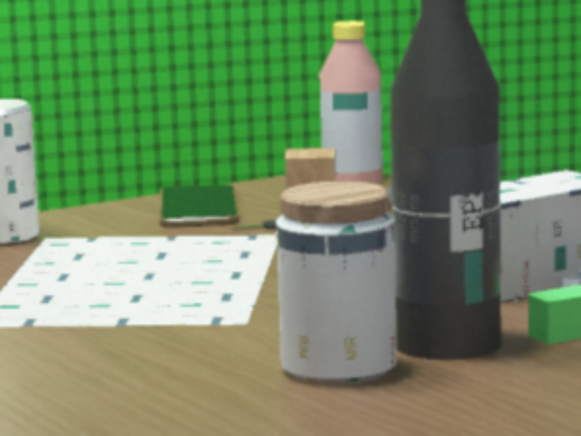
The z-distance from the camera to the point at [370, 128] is 2.09 m.
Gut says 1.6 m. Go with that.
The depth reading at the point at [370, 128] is 2.09 m.
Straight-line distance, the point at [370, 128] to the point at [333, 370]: 0.68 m.
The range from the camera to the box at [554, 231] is 1.67 m.
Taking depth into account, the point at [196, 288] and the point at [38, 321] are 0.15 m apart.
